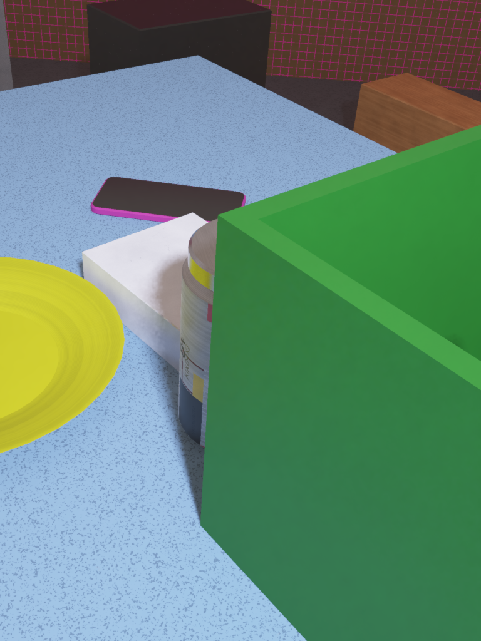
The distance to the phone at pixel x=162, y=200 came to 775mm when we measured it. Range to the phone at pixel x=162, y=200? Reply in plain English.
The camera is separated from the phone at pixel x=162, y=200 by 775mm.
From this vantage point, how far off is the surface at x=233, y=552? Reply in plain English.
The surface at x=233, y=552 has a depth from the camera of 437mm.
